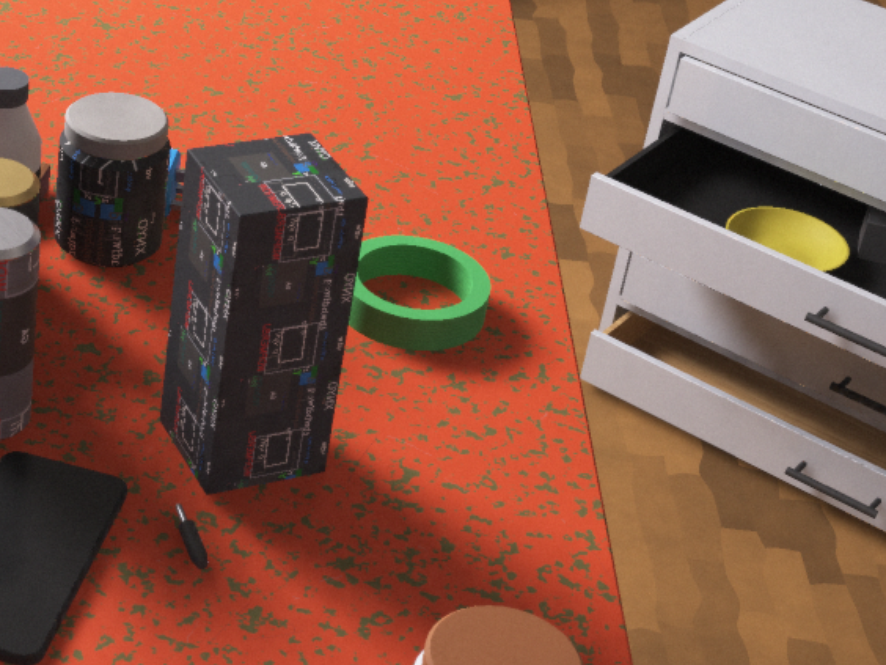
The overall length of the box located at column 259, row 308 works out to 20.2 centimetres.
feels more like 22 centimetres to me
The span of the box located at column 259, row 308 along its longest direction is 20.2 centimetres.
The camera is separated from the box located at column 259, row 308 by 110.3 centimetres.
